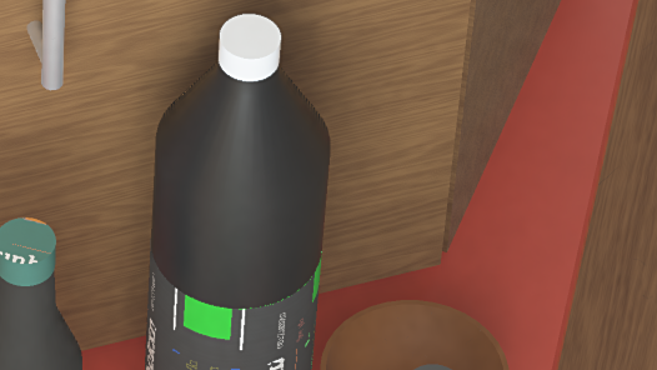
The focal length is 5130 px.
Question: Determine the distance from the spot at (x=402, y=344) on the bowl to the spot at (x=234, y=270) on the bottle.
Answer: About 0.22 m, straight-line.

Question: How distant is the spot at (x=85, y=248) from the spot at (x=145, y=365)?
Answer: Approximately 0.07 m.

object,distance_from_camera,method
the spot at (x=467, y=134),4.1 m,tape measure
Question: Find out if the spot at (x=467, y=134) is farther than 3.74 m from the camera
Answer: Yep.

